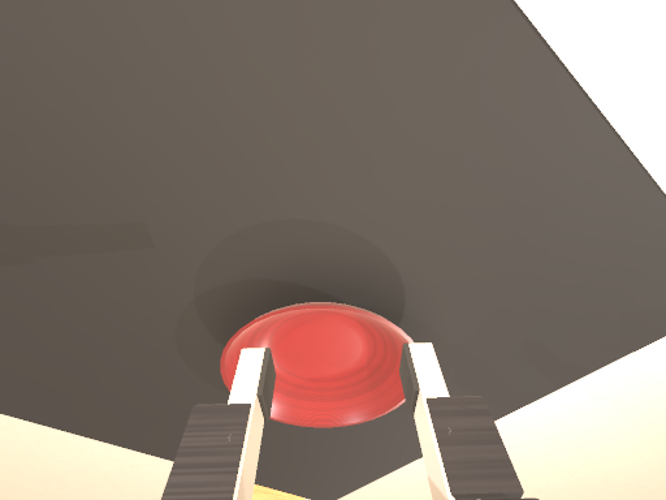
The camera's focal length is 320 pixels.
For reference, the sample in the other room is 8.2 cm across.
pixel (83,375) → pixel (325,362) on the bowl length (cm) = 23.7
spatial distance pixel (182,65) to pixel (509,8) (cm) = 16.1
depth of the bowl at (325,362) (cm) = 29.8
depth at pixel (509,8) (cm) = 15.2
